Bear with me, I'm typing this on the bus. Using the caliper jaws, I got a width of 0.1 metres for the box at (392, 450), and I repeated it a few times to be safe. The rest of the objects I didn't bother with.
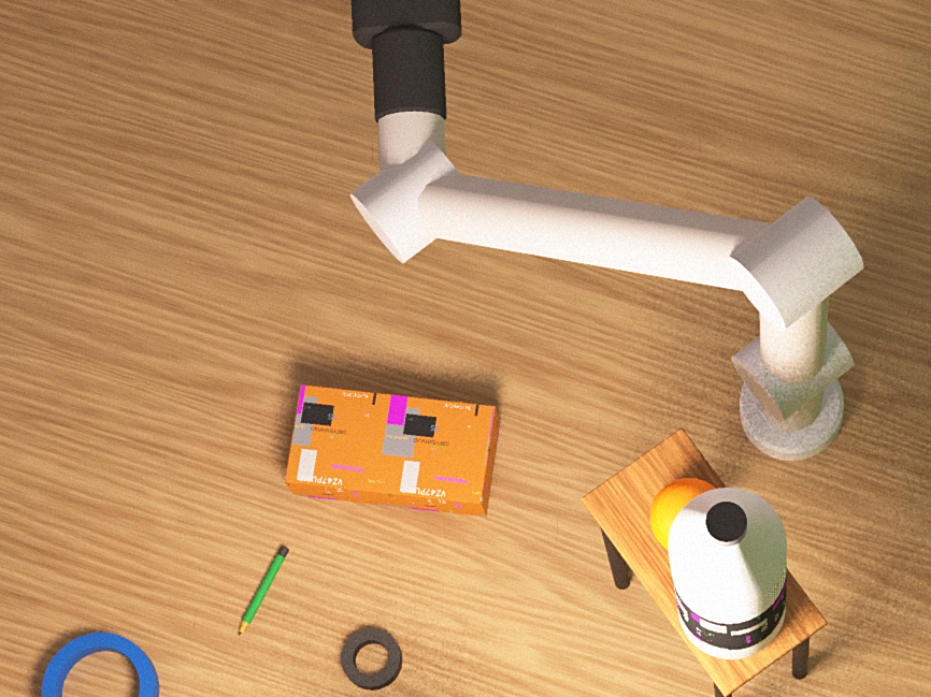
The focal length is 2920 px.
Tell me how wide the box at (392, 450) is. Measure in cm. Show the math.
True size = 10.0 cm (from the question)
No estimate is needed, so the answer is 10.0 cm.
